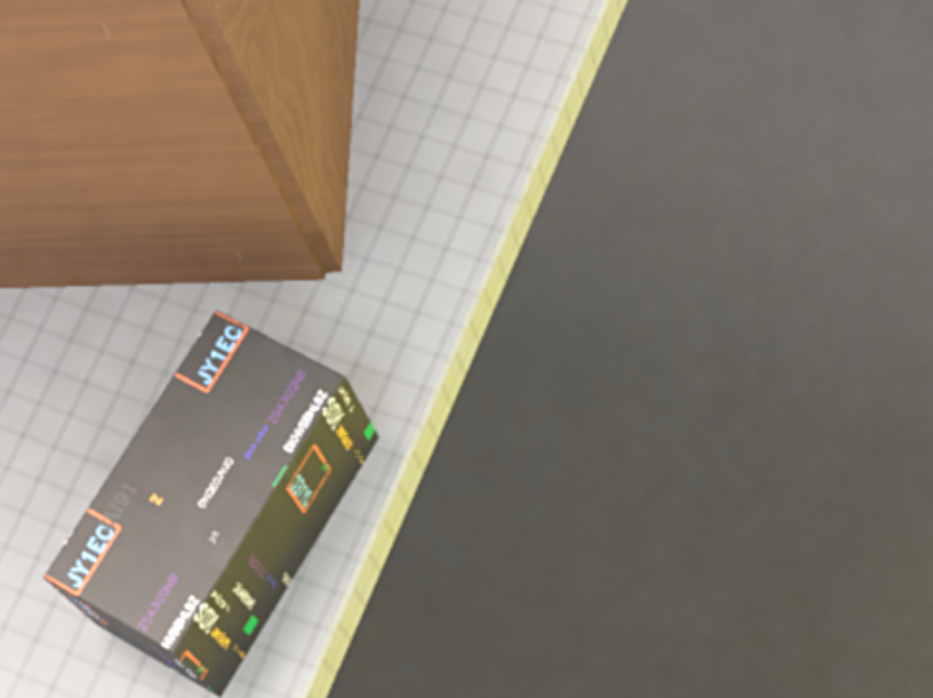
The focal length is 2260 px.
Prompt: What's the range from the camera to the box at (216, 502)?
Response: 87.9 centimetres

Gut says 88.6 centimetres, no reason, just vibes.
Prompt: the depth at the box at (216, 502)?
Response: 87.9 centimetres

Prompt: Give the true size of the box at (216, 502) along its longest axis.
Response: 13 centimetres

